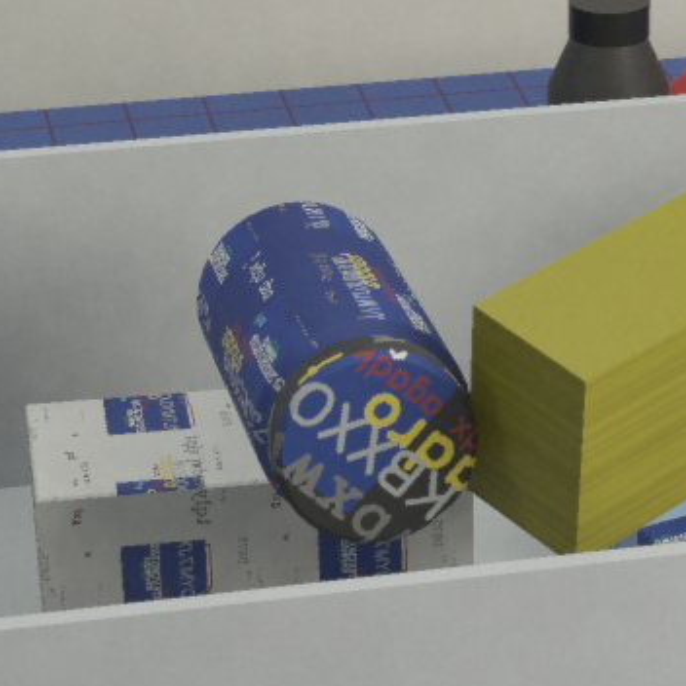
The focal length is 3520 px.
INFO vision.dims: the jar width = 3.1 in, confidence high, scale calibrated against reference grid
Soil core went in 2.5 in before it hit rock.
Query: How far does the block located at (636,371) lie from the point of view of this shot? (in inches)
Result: 49.1 in from the camera.
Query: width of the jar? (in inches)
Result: 3.1 in
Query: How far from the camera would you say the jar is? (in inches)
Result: Depth: 49.3 in.
